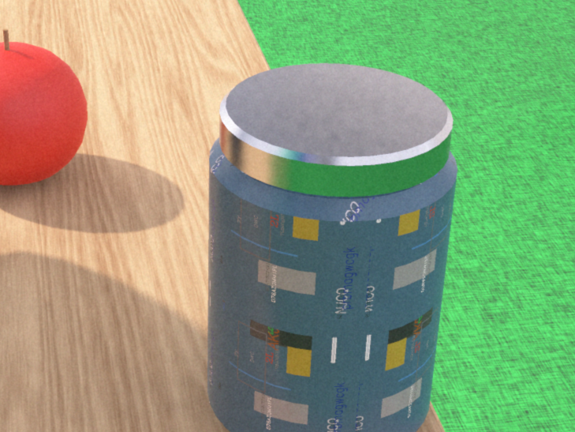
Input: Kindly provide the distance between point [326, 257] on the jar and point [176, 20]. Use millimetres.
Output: 461
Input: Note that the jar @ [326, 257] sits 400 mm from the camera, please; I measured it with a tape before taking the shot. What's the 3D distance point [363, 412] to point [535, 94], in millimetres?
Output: 2421
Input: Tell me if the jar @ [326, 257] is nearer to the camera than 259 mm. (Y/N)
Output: N
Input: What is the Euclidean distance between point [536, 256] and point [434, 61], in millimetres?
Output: 876
